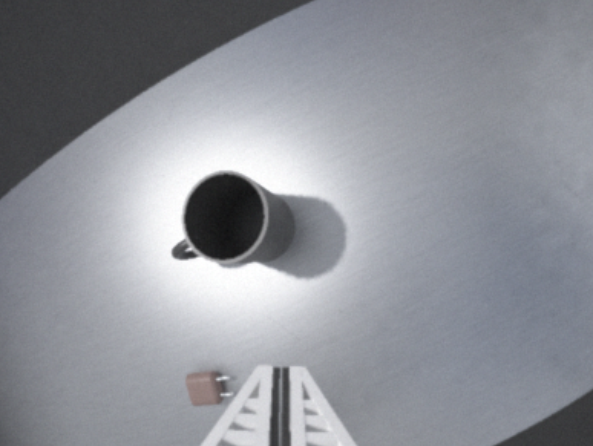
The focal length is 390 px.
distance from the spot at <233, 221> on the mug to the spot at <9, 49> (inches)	70
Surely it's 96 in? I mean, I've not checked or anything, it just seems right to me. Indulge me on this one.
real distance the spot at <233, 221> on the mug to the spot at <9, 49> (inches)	70
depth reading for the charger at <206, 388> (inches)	16
